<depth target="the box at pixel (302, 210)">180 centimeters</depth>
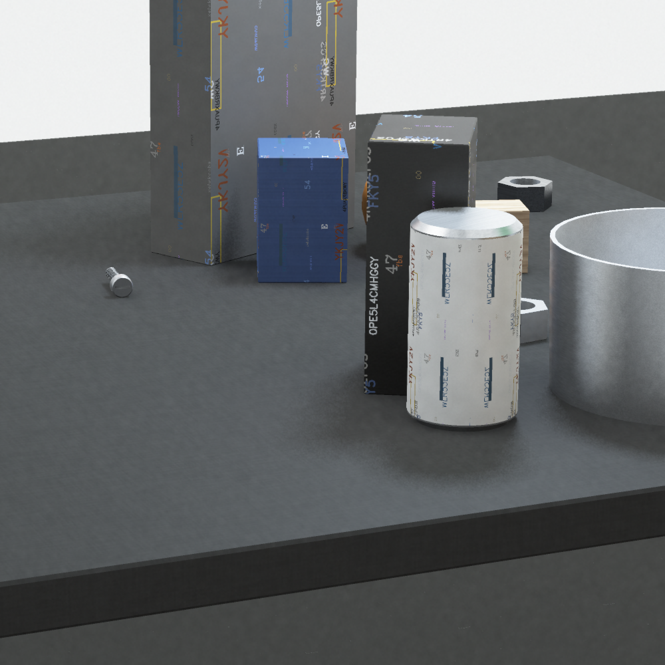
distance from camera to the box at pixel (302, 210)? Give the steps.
Distance from the camera ≈ 180.0 cm (your figure)
Answer: 180.0 cm
